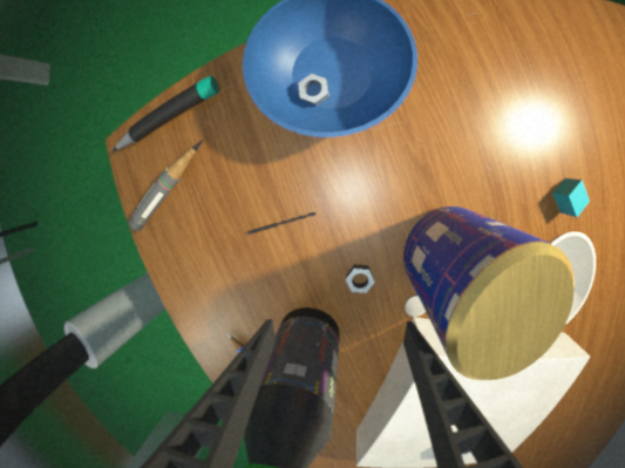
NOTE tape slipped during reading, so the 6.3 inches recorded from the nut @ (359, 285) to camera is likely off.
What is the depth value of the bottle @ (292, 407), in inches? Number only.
4.5
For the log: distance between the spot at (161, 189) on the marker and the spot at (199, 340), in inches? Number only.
6.3
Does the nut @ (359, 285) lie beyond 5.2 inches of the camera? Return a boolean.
True
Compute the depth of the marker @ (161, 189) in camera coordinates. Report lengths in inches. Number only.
7.6
